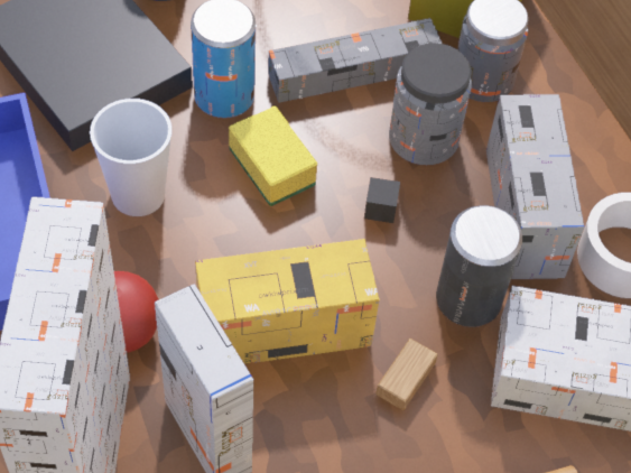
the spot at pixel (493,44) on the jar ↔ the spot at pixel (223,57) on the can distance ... 27.9 centimeters
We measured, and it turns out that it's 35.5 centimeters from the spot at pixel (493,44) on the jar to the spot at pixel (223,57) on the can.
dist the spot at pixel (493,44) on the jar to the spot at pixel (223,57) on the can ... 35.5 centimeters
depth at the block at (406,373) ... 161.5 centimeters
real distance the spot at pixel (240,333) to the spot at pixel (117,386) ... 15.7 centimeters
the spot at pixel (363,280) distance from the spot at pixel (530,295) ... 20.6 centimeters
